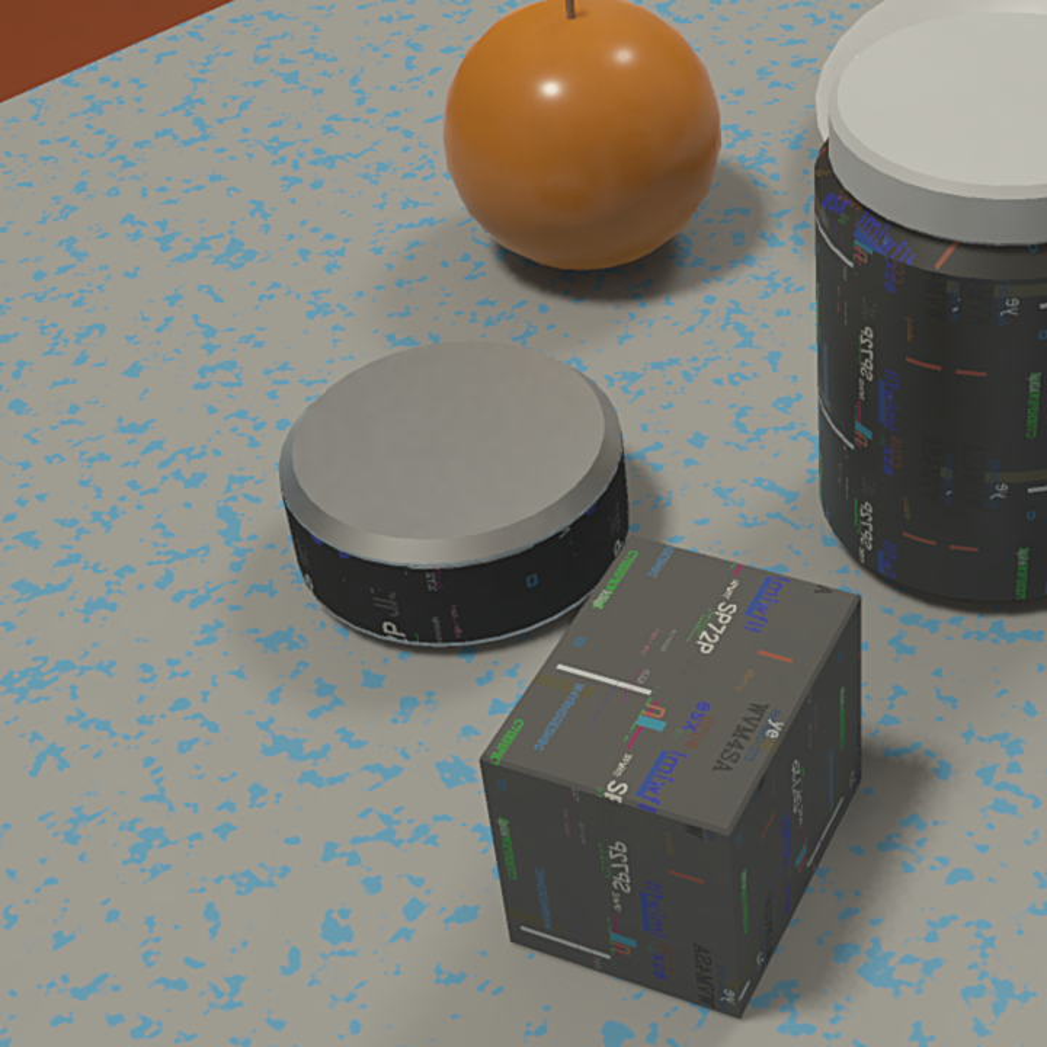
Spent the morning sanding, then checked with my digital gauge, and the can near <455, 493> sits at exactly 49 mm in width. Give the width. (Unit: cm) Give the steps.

Real size = 4.9 cm (as stated)
No estimate is needed, so the answer is 4.9 cm.
